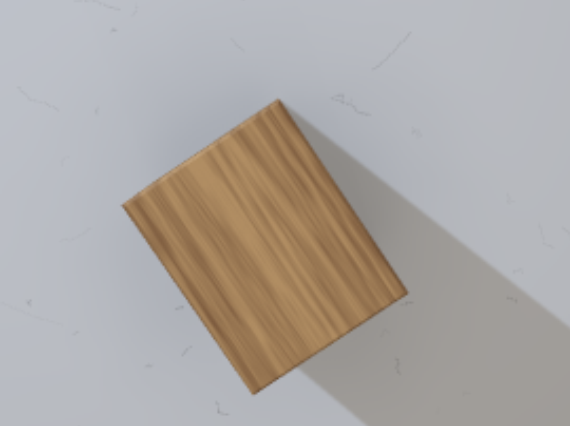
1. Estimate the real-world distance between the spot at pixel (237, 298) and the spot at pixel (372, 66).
about 2.8 inches
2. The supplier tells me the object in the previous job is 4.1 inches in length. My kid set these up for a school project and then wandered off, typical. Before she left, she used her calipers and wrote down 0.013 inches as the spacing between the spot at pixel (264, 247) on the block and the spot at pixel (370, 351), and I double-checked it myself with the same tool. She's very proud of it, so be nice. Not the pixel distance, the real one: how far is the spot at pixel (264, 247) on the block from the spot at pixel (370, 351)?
0.013 inches can't be right. It looks like about 2.4 inches.
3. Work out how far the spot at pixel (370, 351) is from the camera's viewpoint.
about 8.8 inches
